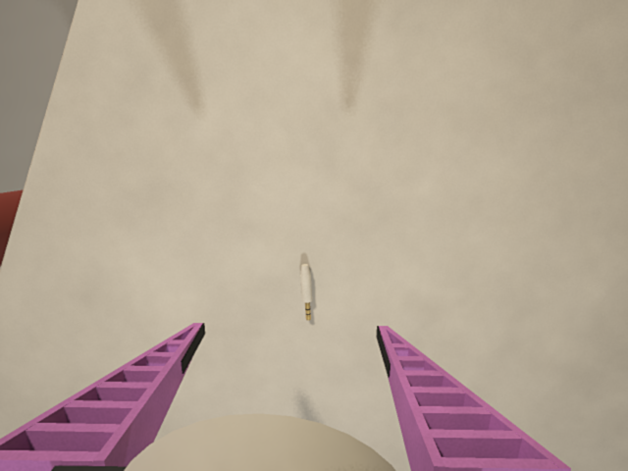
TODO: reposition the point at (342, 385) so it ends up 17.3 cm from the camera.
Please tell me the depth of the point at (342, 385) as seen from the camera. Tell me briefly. The camera depth at the point at (342, 385) is 25.7 cm.
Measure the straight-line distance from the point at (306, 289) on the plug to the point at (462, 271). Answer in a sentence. Measured point to point, the point at (306, 289) on the plug and the point at (462, 271) are 10.5 cm apart.
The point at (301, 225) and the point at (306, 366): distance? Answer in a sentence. Going straight from the point at (301, 225) to the point at (306, 366) covers 10.3 cm.
